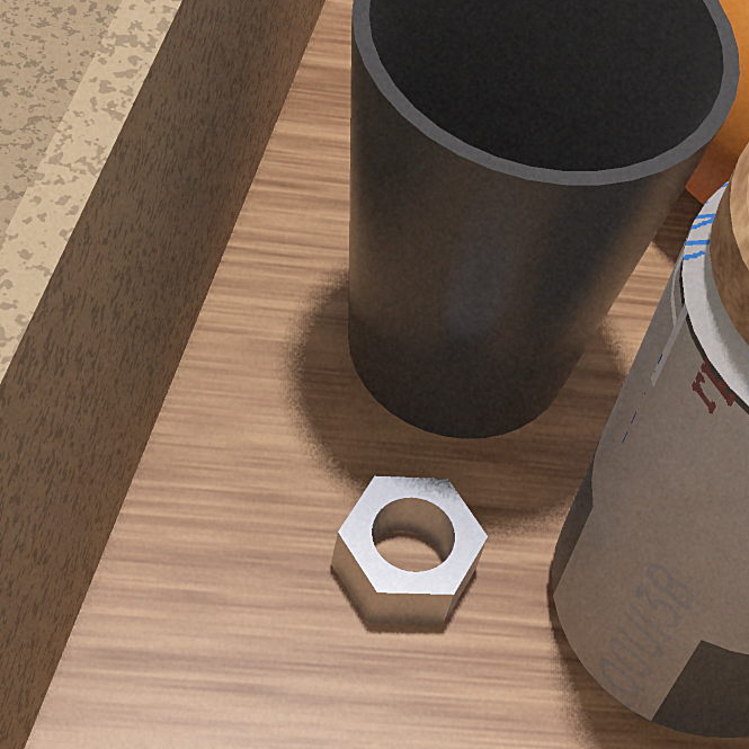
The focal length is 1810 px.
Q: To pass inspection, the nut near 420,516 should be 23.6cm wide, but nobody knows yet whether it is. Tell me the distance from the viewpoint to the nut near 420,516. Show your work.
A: True span ≈ 2.6 cm
Endpoints: (349, 516), (465, 584)
Apparent span = √((465 - 349)² + (584 - 516)²) = 134 px
Depth = focal length × true span / apparent span = 1810 × 2.6 / 134 = 35.1 cm
